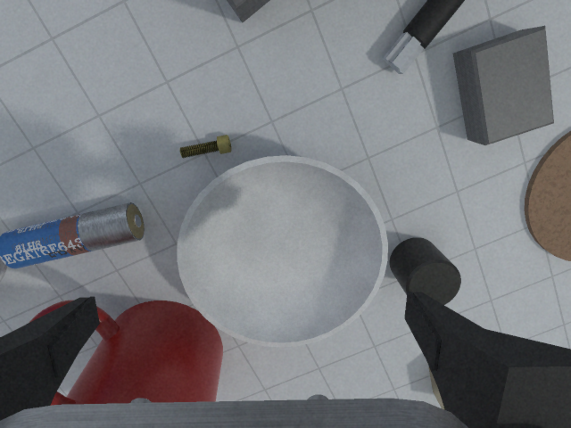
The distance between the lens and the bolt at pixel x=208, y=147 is 20 centimetres.
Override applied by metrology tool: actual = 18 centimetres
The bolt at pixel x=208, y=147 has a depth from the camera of 18 centimetres.
